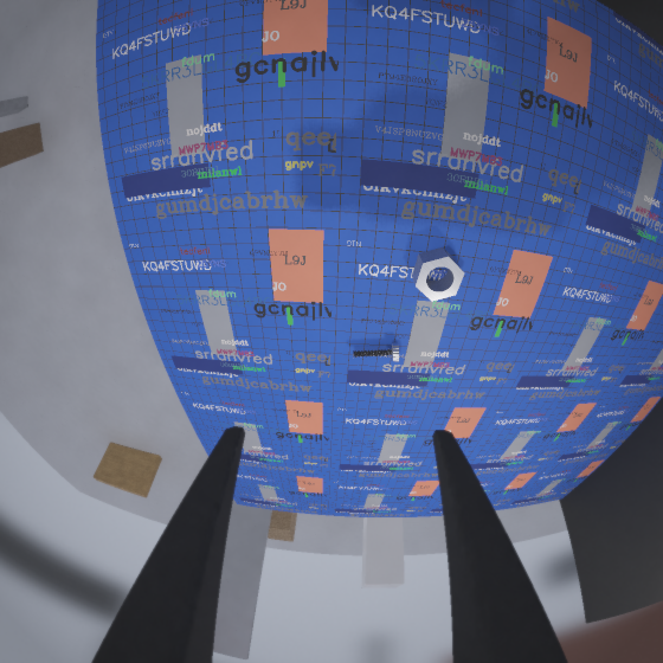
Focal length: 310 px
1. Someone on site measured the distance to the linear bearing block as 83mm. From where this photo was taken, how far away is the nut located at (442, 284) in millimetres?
266mm
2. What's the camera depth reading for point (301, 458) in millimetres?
483mm
